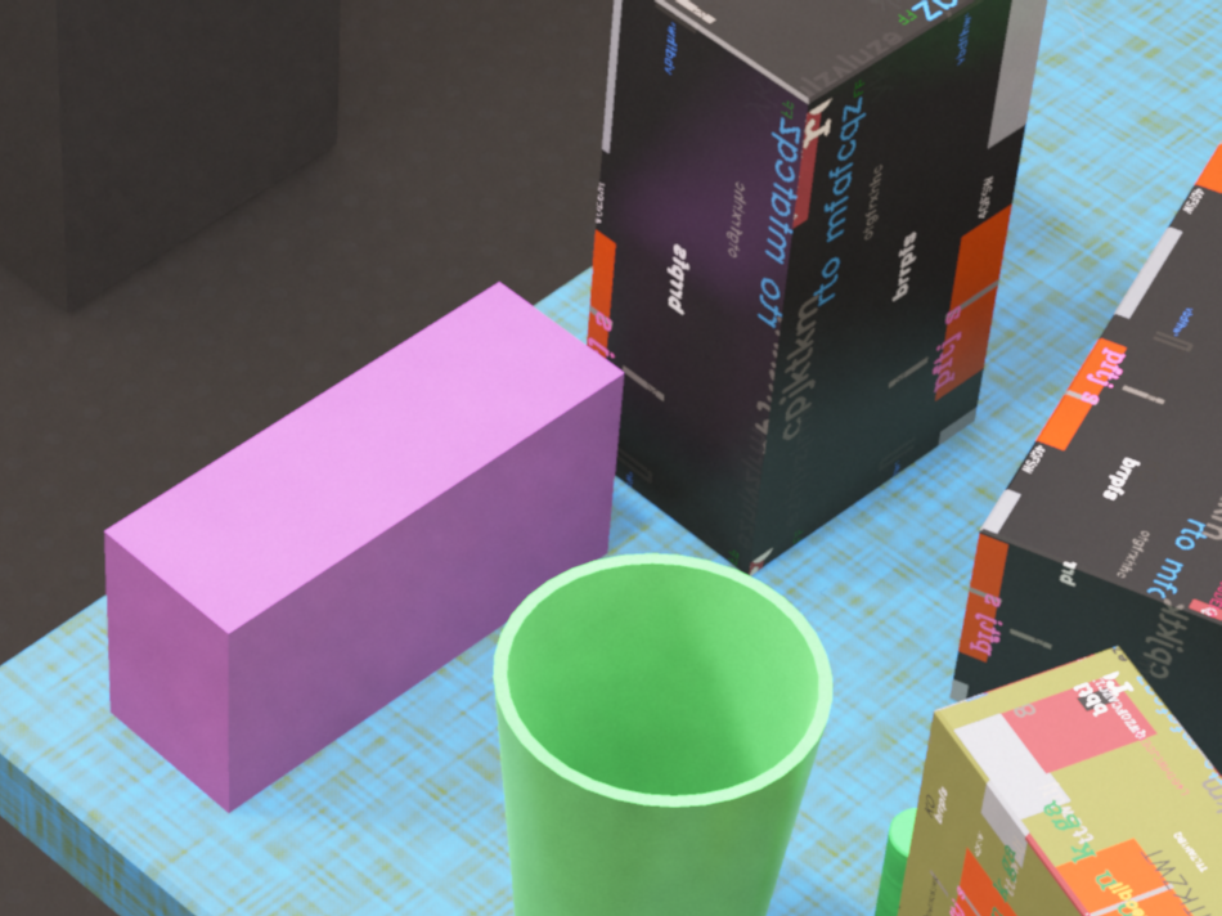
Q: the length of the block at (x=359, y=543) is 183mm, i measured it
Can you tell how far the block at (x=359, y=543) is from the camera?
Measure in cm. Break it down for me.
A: Physical size ≈ 18.3 cm (your figure)
Opposite edges: (110, 711), (614, 365)
Apparent size = √((614 − 110)² + (711 − 365)²) = 611 px
Focal length ≈ 4260 px
Depth = focal length × physical size / apparent size = 4260 × 18.3 / 611 = 127.6 cm
